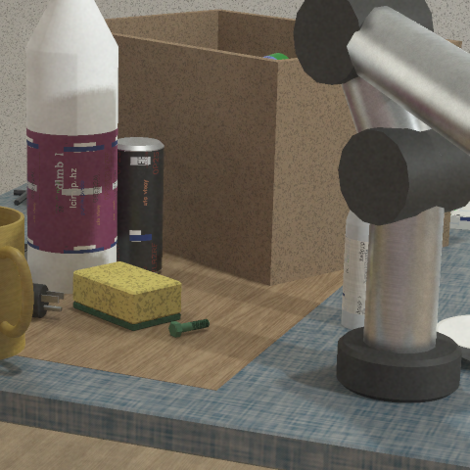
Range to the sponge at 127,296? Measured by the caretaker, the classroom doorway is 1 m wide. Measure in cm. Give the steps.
Real size ≈ 10.5 cm
Edge pixels: (74, 278), (180, 314)
Size in pixels = √((180 - 74)² + (314 - 278)²) = 112 px
Focal length ≈ 1510 px
Depth = focal length × real size / size in pixels = 1510 × 10.5 / 112 = 141.6 cm
